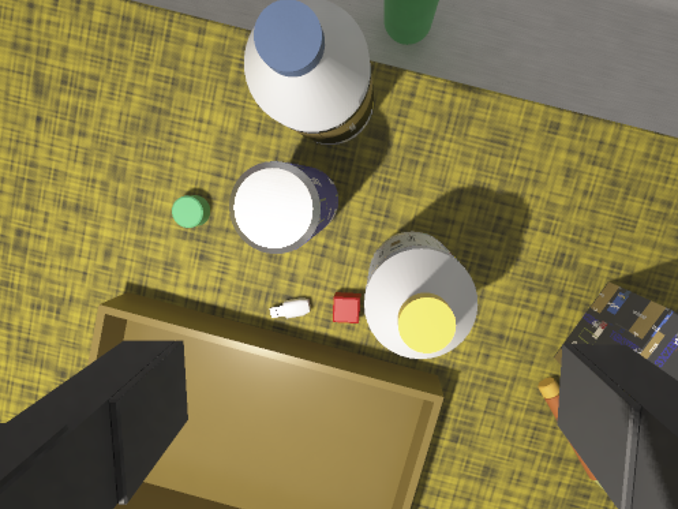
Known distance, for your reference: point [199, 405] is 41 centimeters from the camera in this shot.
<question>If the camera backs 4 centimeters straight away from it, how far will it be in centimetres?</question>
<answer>45</answer>
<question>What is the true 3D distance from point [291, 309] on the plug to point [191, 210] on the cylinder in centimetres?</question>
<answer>9.5</answer>
